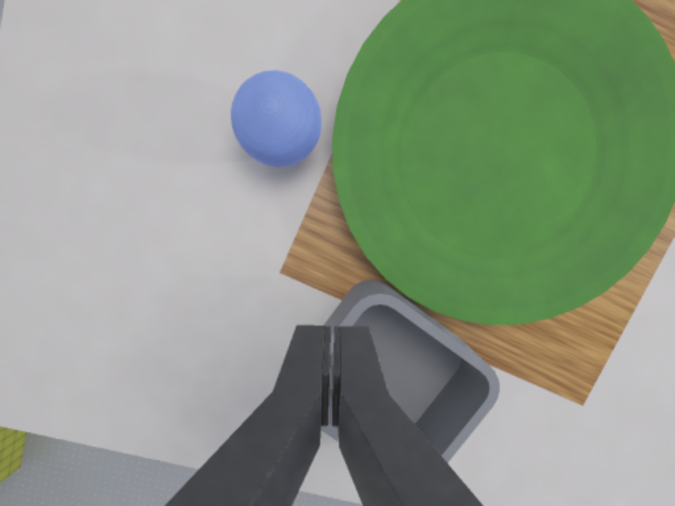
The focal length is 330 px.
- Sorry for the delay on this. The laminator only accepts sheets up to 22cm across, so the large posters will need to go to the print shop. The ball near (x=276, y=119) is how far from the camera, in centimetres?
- Roughly 18.2 cm.
